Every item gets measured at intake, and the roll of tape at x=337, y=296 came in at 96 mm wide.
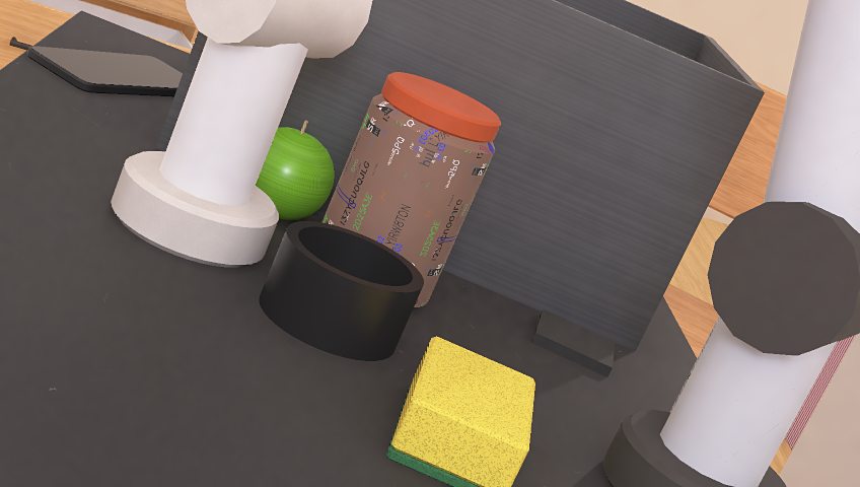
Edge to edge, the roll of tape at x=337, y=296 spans 96 mm.
